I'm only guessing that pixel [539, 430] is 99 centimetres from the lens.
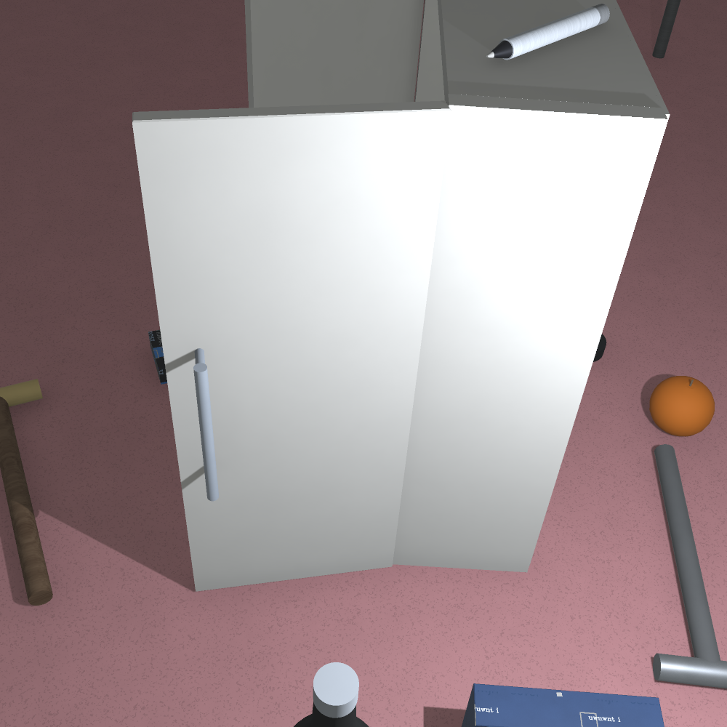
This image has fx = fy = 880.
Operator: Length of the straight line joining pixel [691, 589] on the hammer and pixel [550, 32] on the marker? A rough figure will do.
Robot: 62 centimetres or so.
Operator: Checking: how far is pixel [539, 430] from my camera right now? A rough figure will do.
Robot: Looks like 85 centimetres.
